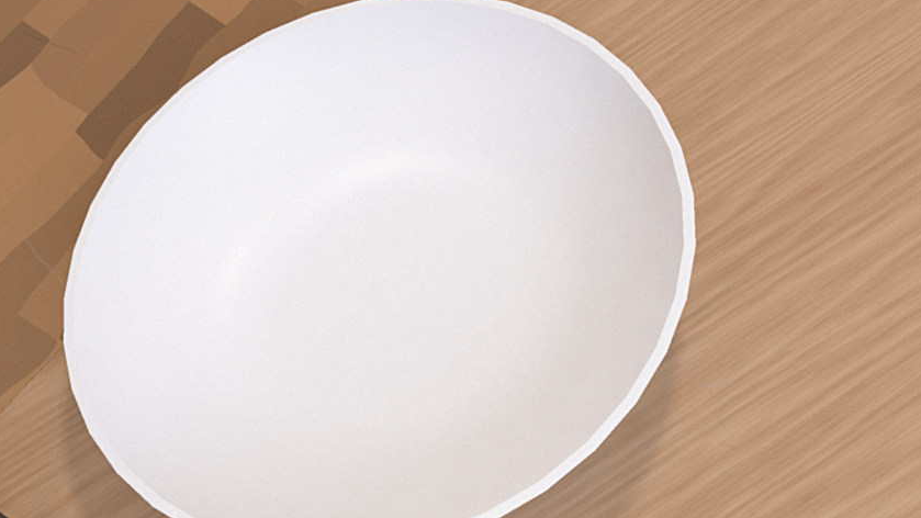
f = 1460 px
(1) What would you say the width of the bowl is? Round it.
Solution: I'd put it at 0.18 m.
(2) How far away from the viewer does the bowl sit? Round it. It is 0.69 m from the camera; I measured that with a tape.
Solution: 0.69 m from the camera.
